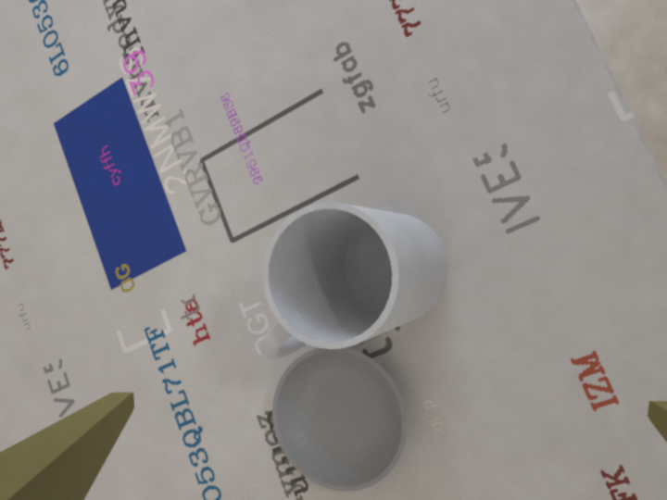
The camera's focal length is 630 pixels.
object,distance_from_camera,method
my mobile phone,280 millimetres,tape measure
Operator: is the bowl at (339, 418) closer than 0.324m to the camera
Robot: No
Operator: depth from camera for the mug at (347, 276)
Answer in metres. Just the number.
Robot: 0.392
